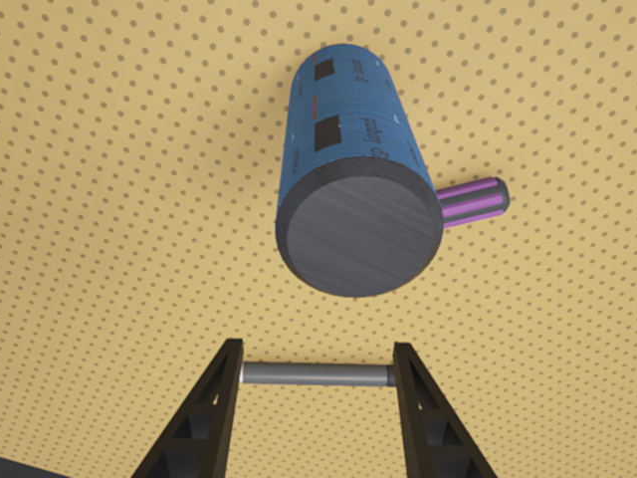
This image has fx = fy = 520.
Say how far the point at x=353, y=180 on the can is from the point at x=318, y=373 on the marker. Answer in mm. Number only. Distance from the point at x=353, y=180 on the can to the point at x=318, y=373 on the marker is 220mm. 220
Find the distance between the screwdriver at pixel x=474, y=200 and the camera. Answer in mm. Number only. 250
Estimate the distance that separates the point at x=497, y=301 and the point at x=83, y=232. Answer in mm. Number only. 237
